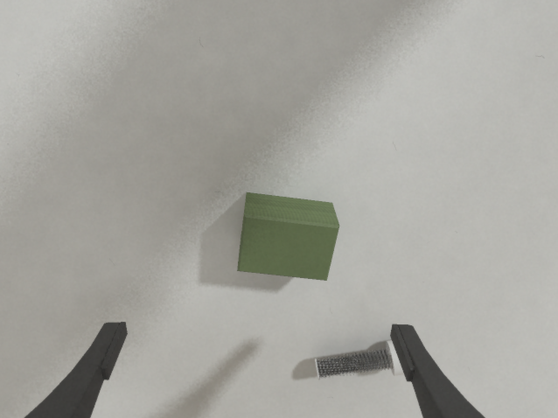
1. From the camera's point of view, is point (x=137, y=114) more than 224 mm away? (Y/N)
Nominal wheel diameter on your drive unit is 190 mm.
N
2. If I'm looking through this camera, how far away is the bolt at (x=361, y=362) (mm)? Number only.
244
